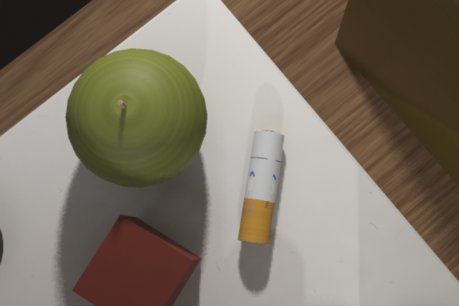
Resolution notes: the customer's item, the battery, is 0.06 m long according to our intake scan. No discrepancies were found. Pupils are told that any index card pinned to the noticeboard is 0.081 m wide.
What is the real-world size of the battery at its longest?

0.06 m

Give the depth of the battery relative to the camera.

0.383 m

